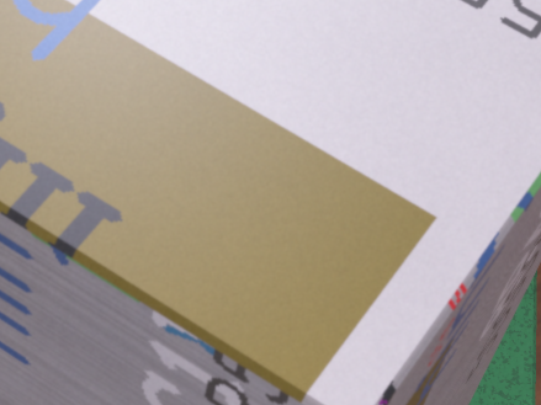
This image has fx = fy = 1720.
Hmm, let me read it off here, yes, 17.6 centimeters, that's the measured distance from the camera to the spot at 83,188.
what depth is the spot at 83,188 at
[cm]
17.6 centimeters

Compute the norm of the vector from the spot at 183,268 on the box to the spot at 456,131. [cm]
approximately 3.5 centimeters

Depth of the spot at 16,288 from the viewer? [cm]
approximately 18.4 centimeters

